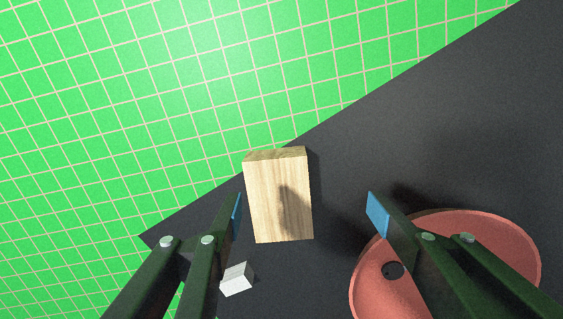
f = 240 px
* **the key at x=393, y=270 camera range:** 0.247 m
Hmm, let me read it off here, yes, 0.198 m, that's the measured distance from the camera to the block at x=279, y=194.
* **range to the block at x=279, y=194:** 0.198 m
